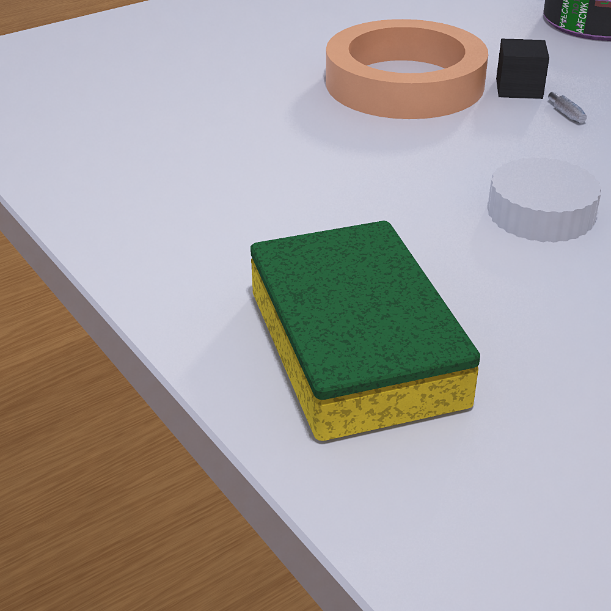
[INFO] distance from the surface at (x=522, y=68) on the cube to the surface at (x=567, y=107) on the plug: 0.04 meters
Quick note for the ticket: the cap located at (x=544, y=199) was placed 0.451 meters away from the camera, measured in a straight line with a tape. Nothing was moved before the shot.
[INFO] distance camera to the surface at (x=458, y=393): 0.353 meters
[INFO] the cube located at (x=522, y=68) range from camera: 0.565 meters
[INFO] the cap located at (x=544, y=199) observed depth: 0.451 meters
